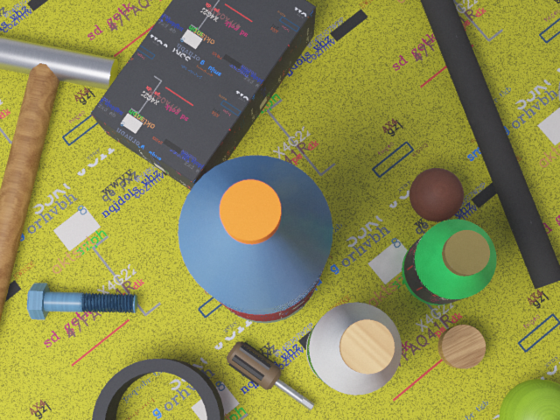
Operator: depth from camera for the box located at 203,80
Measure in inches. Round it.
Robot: 29
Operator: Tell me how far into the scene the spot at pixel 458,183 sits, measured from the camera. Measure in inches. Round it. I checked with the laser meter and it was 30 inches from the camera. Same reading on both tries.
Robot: 30
